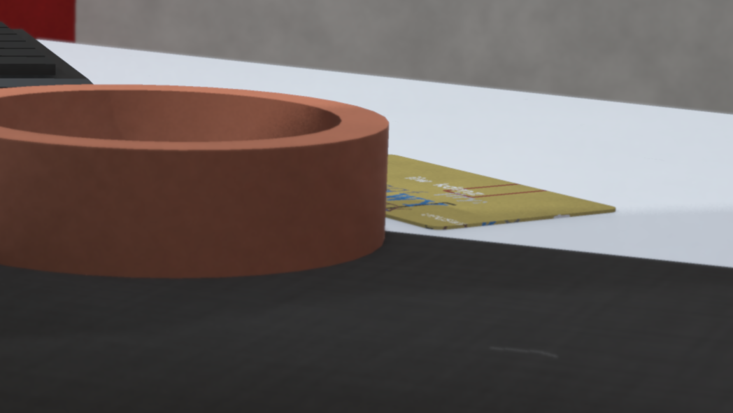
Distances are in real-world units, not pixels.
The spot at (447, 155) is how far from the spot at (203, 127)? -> 0.103 m
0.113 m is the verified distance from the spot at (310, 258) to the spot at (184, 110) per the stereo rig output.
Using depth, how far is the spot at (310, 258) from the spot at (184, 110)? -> 0.113 m
